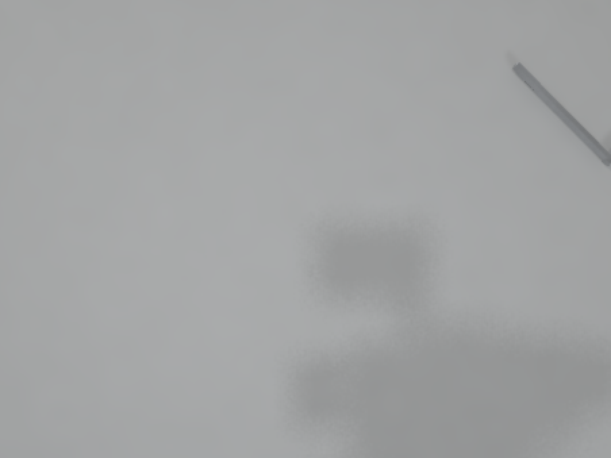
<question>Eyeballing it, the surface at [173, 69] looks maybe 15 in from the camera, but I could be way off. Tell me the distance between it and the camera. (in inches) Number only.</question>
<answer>12.2</answer>
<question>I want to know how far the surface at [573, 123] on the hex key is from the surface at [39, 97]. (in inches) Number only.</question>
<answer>11.1</answer>
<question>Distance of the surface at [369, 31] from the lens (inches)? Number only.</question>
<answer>12.7</answer>
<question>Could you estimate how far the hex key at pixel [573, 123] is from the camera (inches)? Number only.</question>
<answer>12.8</answer>
